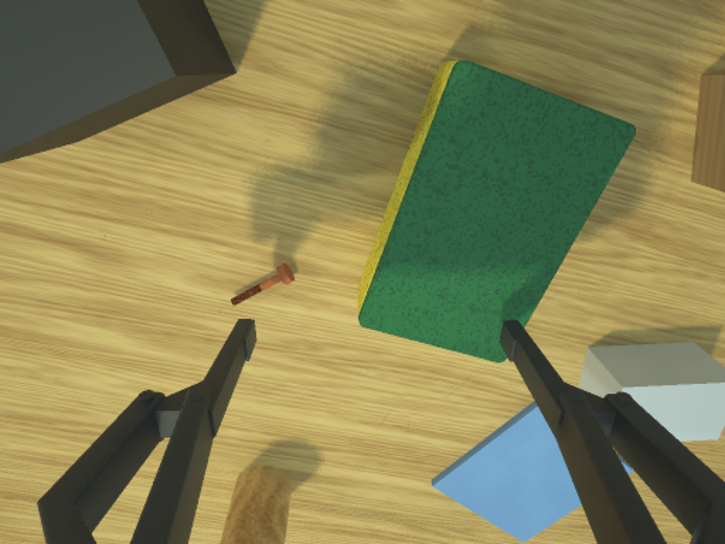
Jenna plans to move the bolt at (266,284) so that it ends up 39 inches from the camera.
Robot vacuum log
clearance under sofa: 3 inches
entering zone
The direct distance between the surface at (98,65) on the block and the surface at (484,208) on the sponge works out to 5 inches.
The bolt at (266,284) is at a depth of 8 inches.
